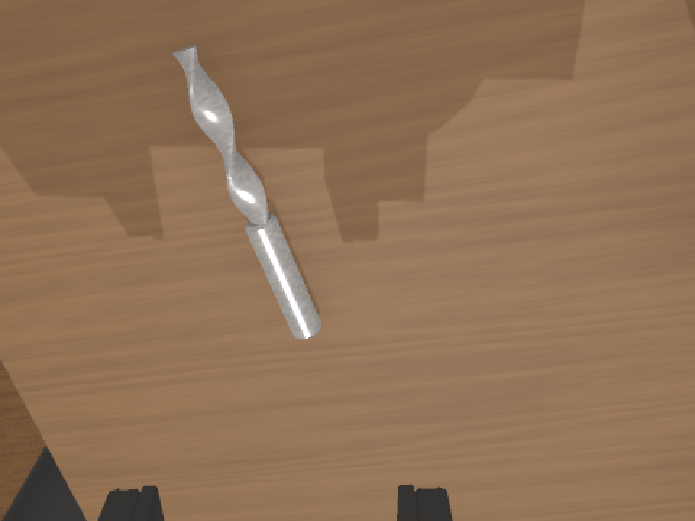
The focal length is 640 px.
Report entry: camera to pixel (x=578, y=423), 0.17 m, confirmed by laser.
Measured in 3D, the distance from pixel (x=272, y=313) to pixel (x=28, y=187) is 0.062 m.
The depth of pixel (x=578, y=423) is 0.17 m.
